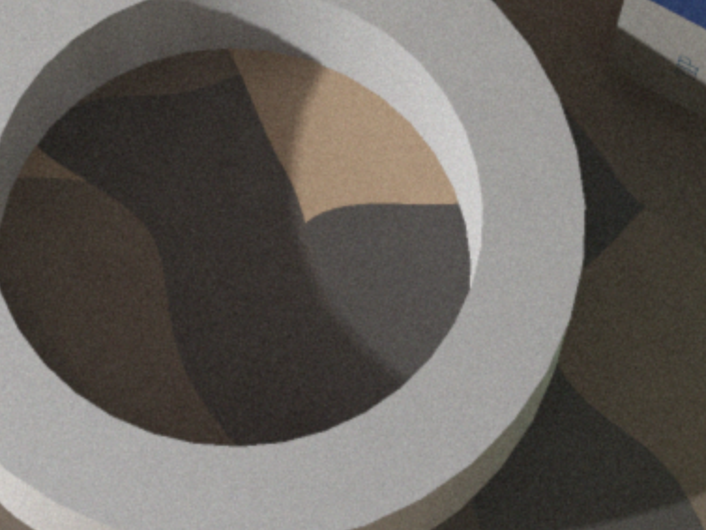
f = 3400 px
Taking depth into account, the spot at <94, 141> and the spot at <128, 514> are 7.4 centimeters apart.
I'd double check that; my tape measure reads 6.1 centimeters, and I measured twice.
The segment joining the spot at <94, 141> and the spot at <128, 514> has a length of 6.1 centimeters.
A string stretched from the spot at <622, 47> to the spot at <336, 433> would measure 7 centimeters.
